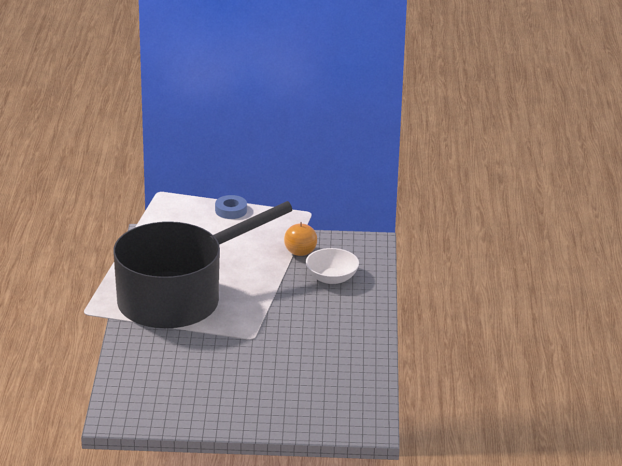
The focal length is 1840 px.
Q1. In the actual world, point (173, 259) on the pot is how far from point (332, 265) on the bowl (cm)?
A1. 31

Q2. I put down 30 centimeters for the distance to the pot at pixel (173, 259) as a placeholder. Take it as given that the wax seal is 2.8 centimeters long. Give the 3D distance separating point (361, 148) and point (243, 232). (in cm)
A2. 61

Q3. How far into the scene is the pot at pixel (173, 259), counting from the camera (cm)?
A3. 358

